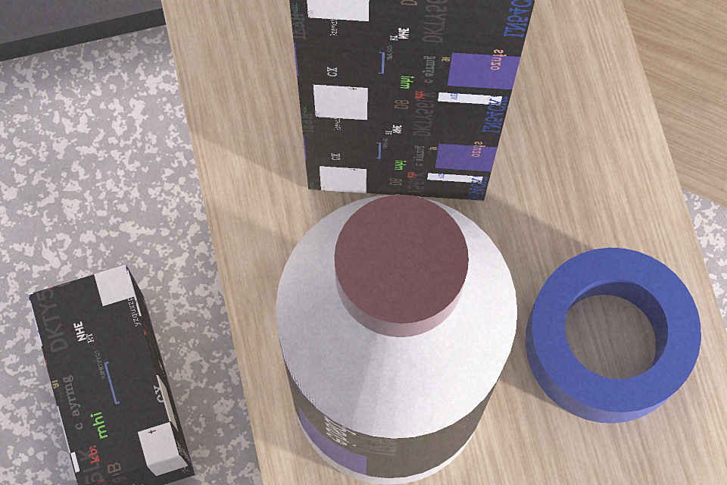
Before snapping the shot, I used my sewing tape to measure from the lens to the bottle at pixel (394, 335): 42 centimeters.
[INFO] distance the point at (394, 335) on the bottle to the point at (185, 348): 76 centimeters
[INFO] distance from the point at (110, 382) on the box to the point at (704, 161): 49 centimeters
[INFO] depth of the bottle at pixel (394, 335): 42 centimeters
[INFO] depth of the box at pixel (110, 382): 105.6 centimeters
